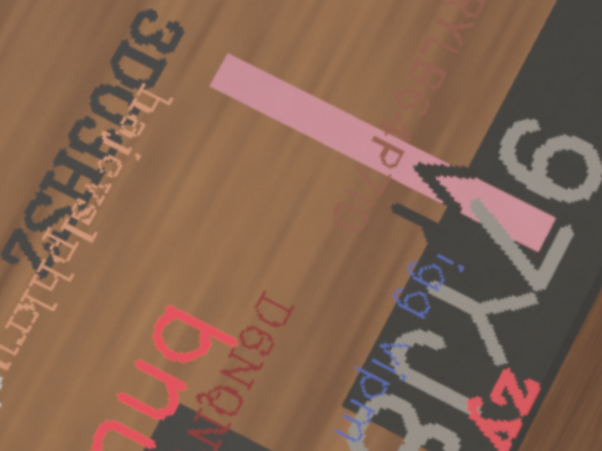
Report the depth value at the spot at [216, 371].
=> Around 69.8 centimeters.
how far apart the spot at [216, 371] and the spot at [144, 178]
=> I'd say 4.3 centimeters.
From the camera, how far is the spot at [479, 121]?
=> 71.8 centimeters, roughly.
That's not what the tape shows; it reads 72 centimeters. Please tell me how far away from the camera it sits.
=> Depth: 72 centimeters.
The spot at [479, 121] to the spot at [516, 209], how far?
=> Straight line: 2 centimeters.
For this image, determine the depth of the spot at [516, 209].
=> Depth: 71.5 centimeters.
